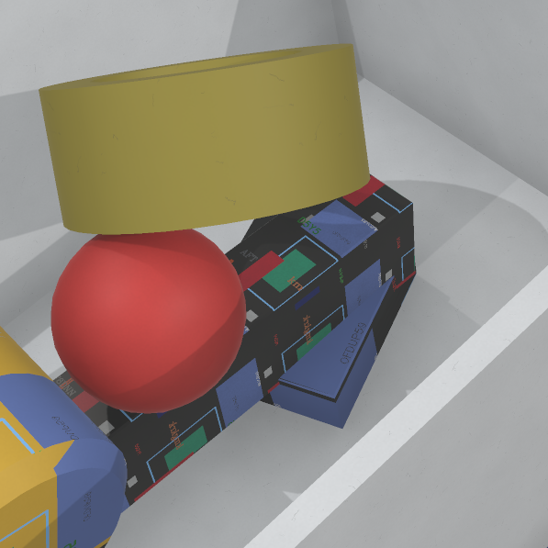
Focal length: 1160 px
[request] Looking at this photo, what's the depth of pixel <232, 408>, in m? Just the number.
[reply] 0.464
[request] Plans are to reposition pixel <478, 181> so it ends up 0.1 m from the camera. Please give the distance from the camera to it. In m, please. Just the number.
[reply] 0.553
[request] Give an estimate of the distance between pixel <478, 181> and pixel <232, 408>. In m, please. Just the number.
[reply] 0.175
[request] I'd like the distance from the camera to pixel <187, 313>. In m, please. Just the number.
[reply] 0.378
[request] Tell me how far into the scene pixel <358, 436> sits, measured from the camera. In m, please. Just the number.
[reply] 0.485
